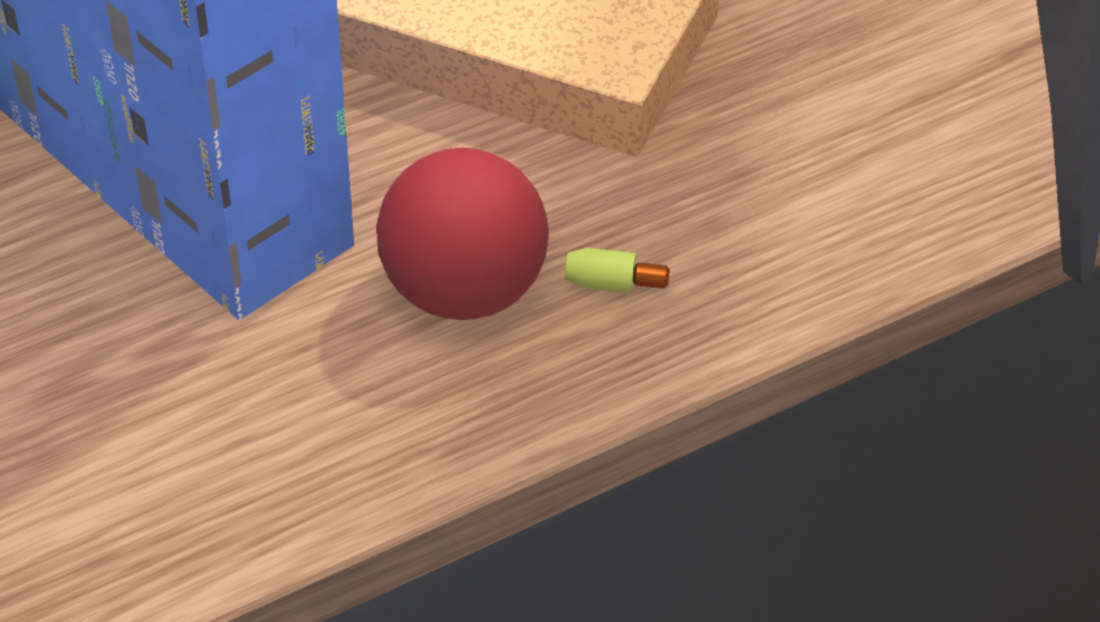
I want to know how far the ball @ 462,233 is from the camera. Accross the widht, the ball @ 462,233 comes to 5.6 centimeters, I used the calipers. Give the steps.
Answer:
True span = 5.6 cm (from the question)
Opposite edges: (376, 233), (548, 233)
Span in pixels = 548 − 376 = 172 px
Focal length ≈ 2130 px
Distance from the camera = focal length × true span / span in pixels = 2130 × 5.6 / 172 = 69.3 cm
